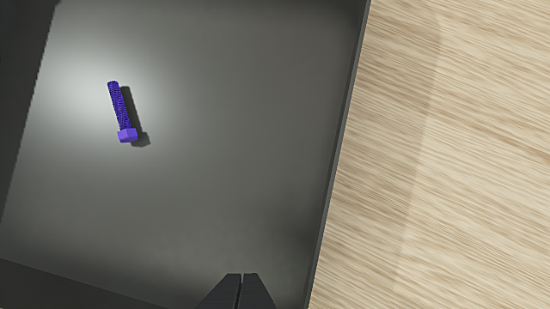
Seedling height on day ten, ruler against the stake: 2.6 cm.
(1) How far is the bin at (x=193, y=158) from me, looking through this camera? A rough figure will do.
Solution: 22 cm.
